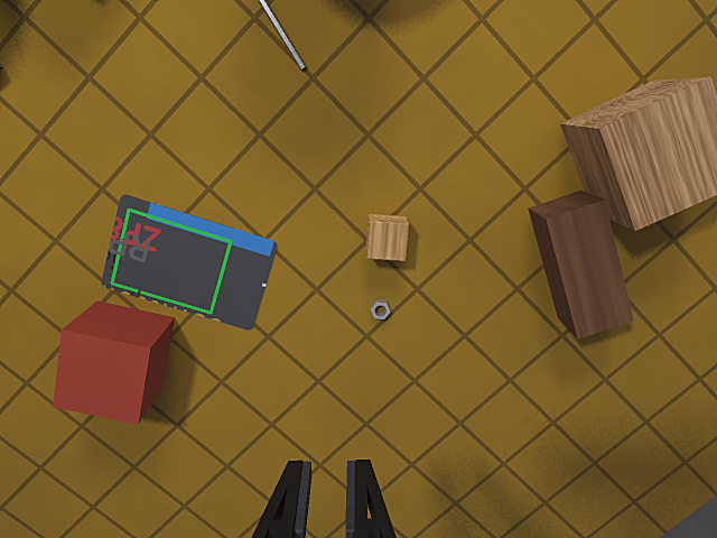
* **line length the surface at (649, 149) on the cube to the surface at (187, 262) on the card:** 9.2 in
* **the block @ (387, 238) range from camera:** 12 in
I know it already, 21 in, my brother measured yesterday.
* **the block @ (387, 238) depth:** 21 in
